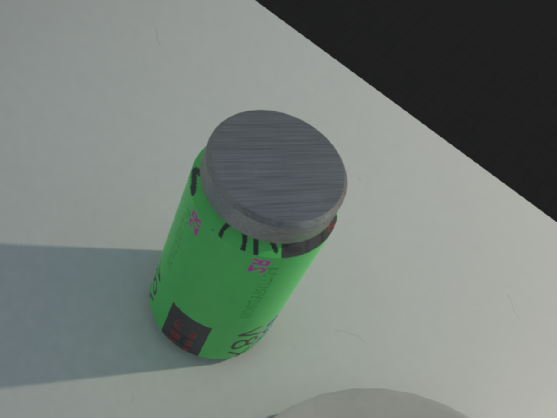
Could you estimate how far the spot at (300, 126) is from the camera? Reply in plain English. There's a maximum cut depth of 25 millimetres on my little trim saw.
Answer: About 342 millimetres.
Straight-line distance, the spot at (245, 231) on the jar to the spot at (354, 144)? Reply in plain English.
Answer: My estimate is 223 millimetres.
